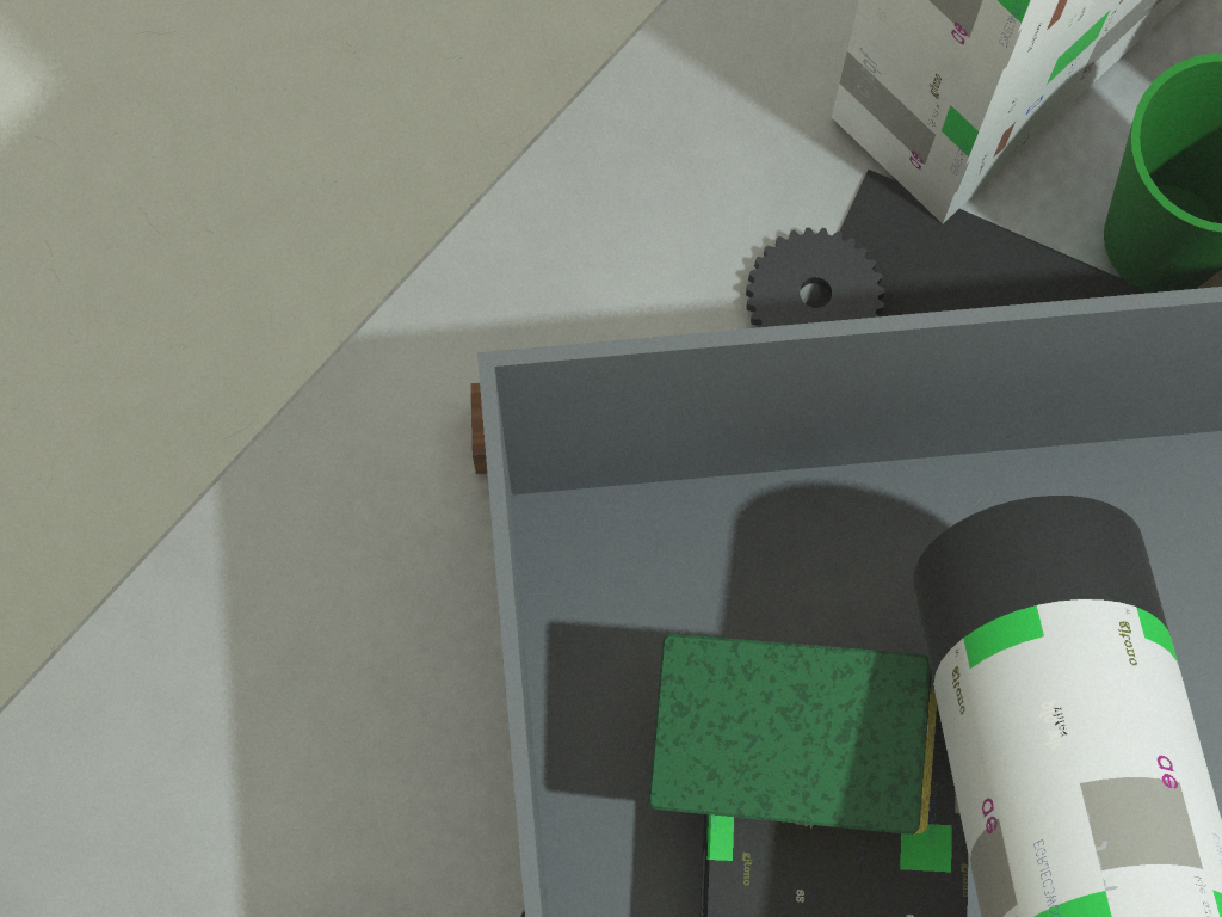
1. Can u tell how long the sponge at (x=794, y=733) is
Somewhere around 3.6 inches.
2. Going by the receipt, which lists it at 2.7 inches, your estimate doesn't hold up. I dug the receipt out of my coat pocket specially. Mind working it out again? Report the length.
That's given as 2.7 inches.
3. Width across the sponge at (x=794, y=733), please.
1.7 inches wide.
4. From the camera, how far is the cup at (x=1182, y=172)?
28.1 inches.
